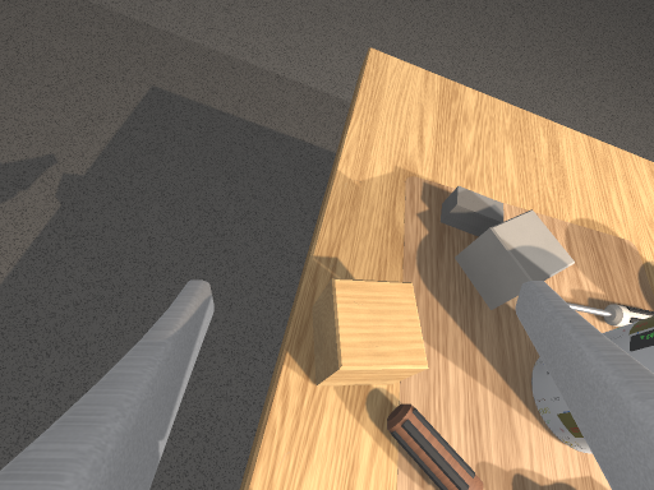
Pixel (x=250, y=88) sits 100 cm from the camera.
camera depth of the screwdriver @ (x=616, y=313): 22.3 cm
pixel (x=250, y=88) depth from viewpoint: 100 cm
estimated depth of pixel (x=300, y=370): 17 cm
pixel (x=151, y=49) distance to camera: 97.4 cm
